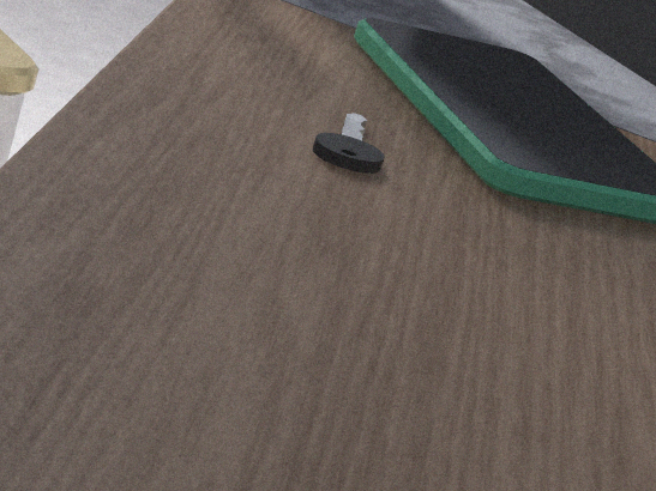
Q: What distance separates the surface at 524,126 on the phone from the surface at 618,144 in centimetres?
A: about 3.3 centimetres
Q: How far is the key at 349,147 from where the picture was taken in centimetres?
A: about 49.7 centimetres
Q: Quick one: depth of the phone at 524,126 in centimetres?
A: about 55.2 centimetres
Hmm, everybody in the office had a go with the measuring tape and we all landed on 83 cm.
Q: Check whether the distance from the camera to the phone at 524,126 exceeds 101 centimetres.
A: no
